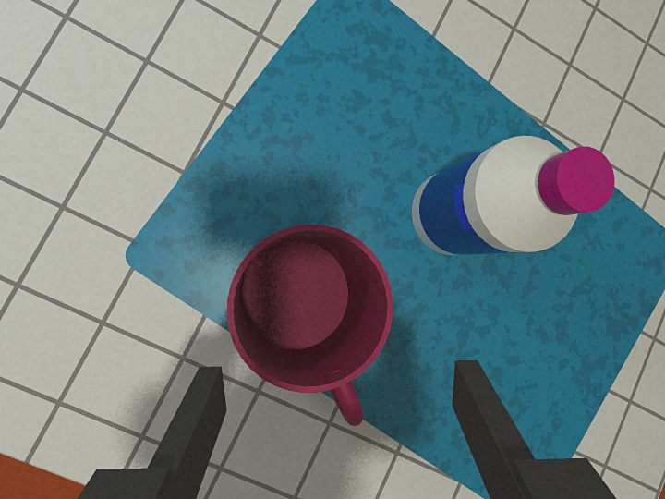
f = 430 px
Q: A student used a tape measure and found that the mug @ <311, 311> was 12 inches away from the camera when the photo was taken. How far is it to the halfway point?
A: 6 inches.
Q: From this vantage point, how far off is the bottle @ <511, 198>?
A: Approximately 8.6 inches.
